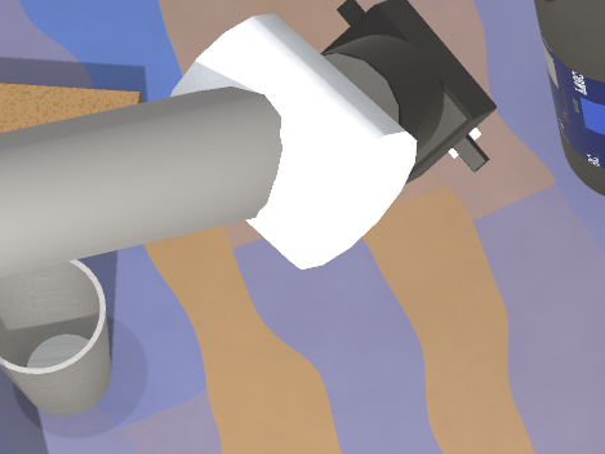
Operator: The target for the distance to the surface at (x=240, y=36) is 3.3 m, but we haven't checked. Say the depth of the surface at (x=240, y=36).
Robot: ~2.44 m
